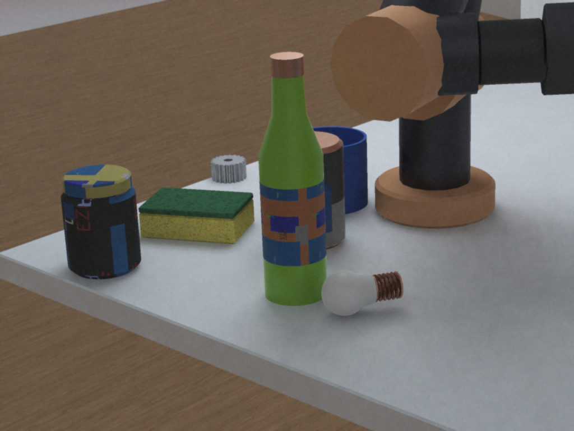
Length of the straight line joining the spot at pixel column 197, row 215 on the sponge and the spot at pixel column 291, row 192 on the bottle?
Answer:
About 21.8cm.
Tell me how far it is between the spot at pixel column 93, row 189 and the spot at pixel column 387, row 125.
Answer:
That's roughly 61.3cm.
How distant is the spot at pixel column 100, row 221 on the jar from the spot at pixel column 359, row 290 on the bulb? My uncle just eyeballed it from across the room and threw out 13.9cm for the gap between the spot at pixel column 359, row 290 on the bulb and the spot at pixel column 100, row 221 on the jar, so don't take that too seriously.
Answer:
Around 27.2cm, point to point.
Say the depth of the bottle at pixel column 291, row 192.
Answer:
115.7cm from the camera.
